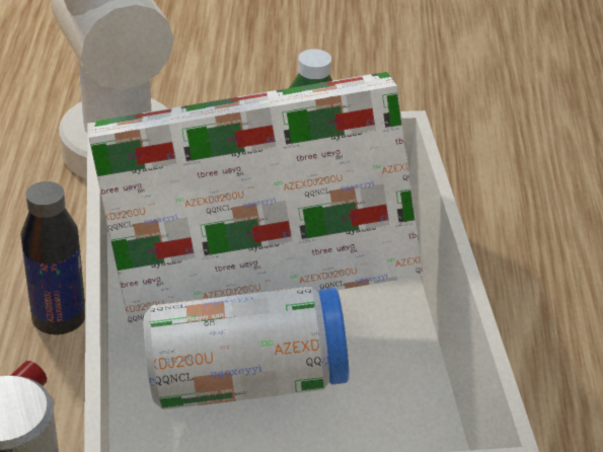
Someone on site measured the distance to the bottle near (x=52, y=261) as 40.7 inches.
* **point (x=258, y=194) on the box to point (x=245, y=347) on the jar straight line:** 5.3 inches
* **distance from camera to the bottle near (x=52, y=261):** 40.7 inches
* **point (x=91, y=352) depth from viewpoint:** 35.7 inches
